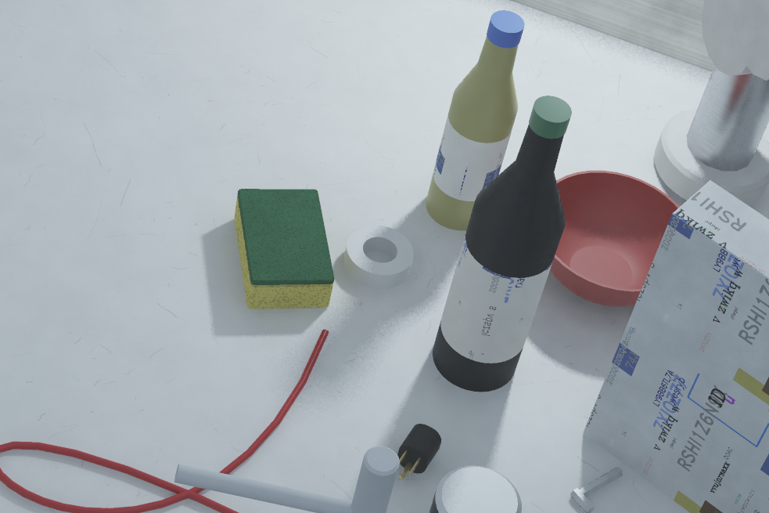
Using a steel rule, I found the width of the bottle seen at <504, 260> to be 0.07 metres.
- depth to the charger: 1.36 metres
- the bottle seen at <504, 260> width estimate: 0.07 metres
